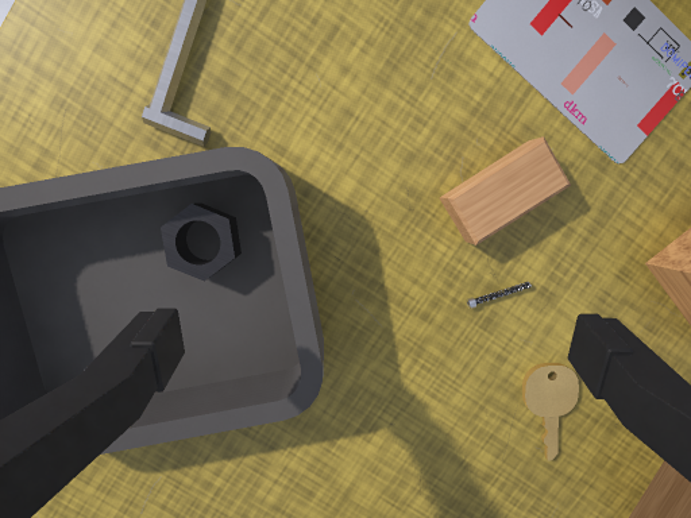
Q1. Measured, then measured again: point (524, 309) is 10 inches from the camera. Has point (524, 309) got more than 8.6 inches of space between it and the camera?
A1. yep

